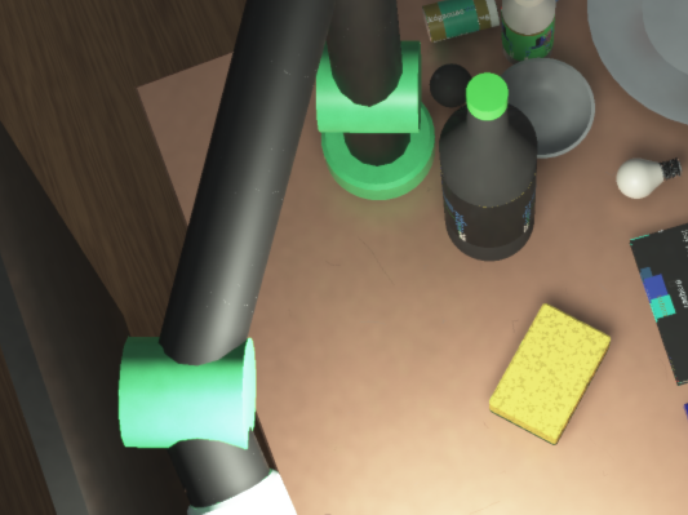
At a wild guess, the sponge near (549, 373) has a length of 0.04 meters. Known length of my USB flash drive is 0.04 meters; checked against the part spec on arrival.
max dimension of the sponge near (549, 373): 0.1 meters.
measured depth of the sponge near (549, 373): 1.8 meters.
